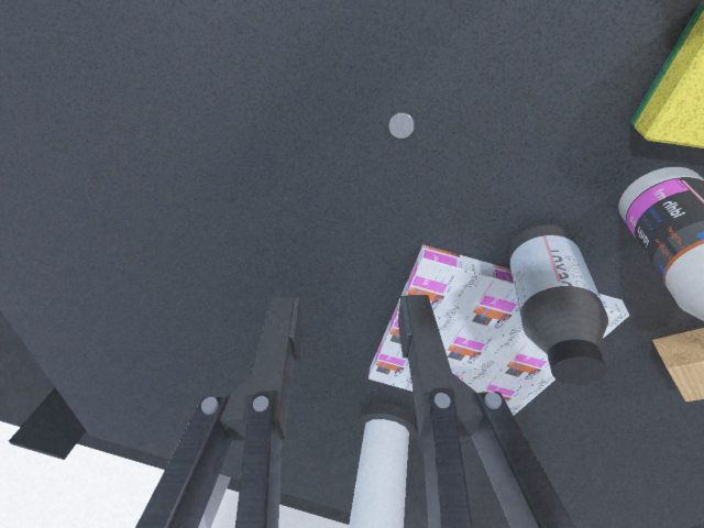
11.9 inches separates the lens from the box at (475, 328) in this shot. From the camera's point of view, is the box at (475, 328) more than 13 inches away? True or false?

False

